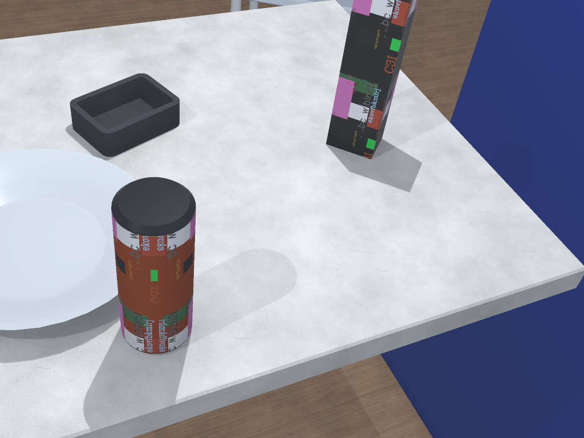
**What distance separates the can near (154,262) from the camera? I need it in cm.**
About 45.7 cm.

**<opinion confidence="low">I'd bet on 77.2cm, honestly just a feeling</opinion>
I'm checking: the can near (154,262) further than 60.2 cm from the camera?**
No.

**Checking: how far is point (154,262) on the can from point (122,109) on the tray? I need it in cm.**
About 31.8 cm.

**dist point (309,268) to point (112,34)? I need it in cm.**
About 40.7 cm.

